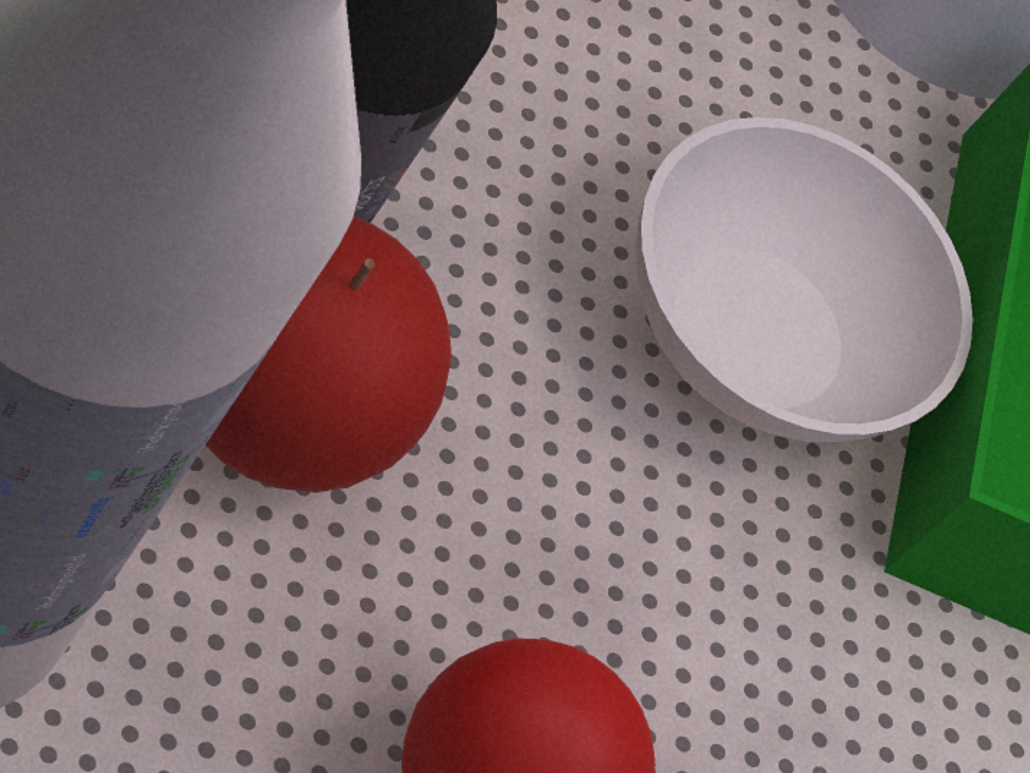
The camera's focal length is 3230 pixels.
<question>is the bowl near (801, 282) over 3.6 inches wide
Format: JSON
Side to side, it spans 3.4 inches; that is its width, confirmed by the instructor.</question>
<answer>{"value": false}</answer>
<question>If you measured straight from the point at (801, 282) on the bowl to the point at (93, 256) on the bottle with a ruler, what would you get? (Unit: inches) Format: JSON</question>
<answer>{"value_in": 12.8}</answer>
